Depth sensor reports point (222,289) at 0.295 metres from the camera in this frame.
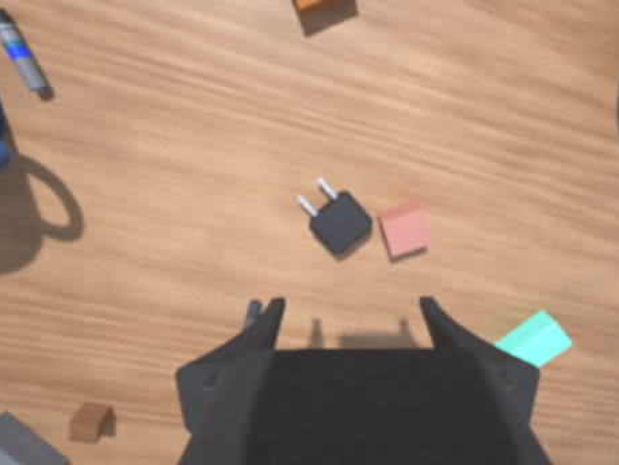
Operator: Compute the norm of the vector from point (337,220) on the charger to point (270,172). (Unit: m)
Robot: 0.06
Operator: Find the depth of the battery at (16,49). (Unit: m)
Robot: 0.233
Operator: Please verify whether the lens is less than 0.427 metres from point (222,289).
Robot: yep
